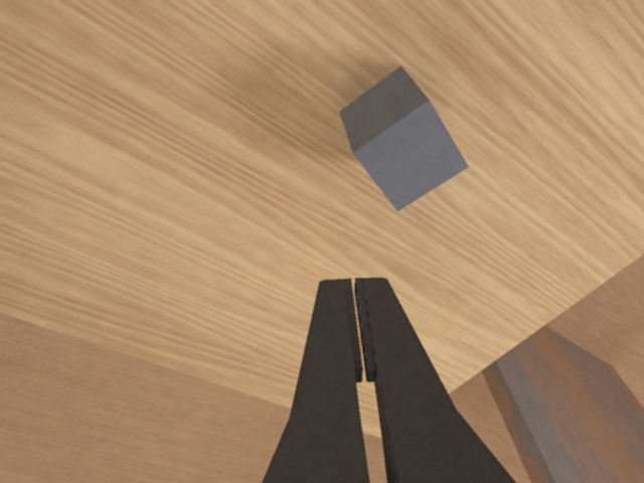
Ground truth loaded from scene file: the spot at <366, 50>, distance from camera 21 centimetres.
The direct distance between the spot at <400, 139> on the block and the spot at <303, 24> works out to 7 centimetres.
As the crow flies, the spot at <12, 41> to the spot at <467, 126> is 22 centimetres.
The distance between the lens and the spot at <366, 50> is 21 centimetres.
